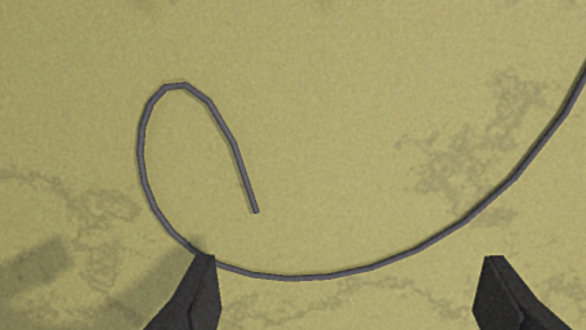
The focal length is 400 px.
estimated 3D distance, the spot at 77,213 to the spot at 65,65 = 9.2 centimetres.
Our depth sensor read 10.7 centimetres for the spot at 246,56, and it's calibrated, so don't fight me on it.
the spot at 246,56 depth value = 10.7 centimetres.
